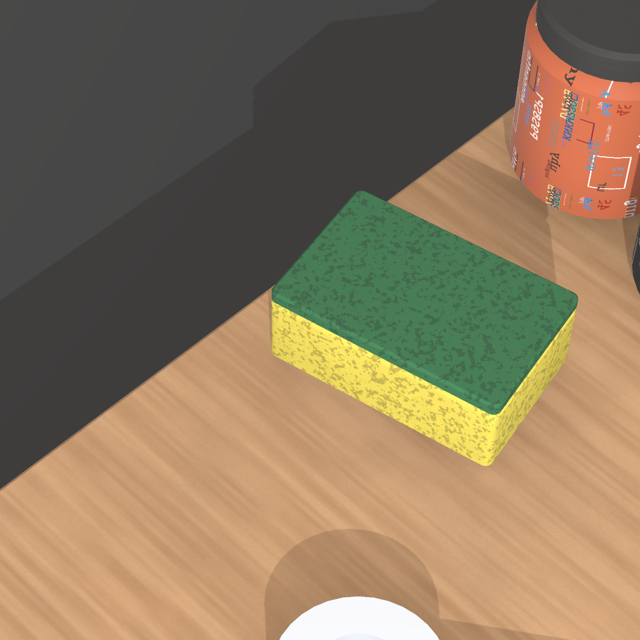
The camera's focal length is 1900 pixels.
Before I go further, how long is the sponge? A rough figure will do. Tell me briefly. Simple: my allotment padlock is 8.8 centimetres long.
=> My estimate is 11 centimetres.
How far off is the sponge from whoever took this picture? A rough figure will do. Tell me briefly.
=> 71 centimetres, roughly.
